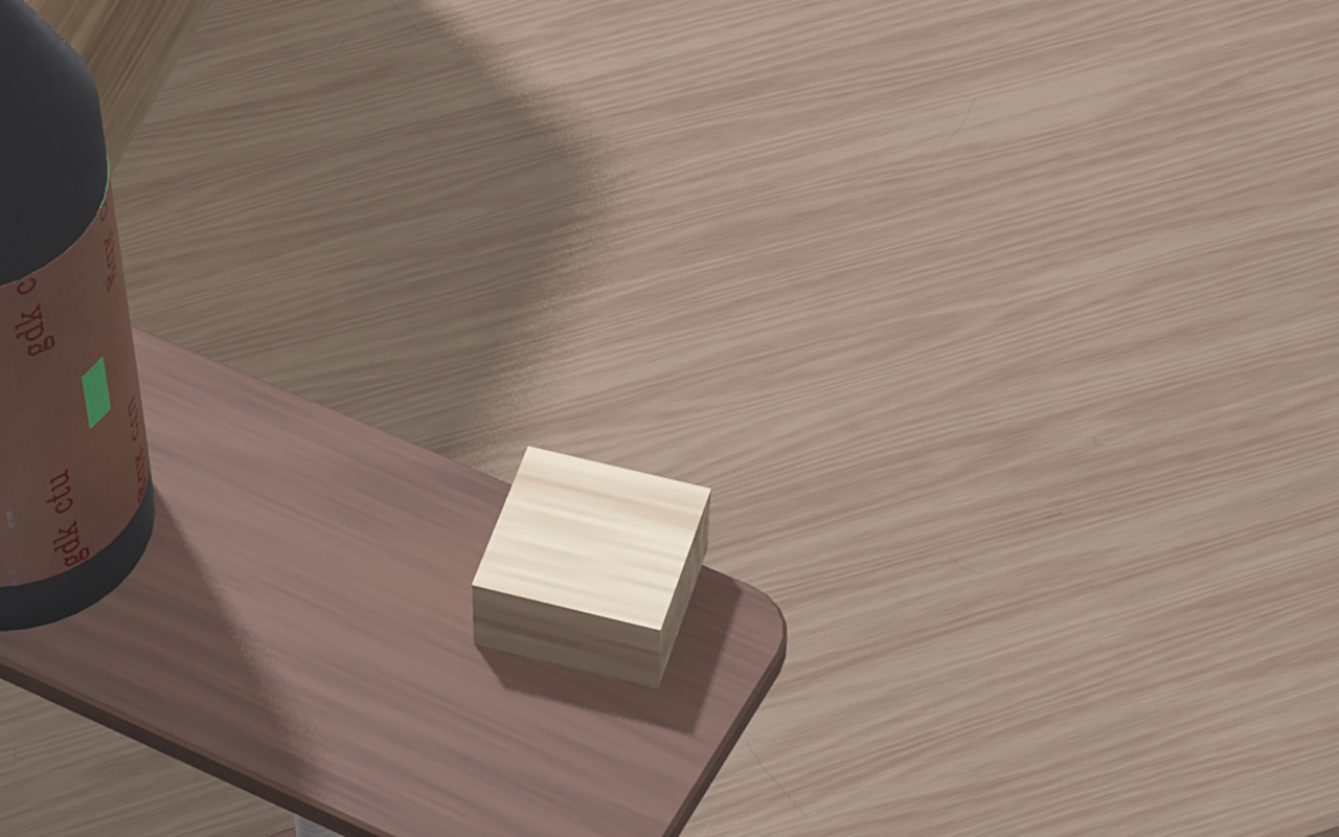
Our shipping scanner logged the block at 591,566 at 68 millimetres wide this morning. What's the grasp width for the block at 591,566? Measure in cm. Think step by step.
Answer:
Actual span = 6.8 cm (your figure)
So the width is 6.8 cm.
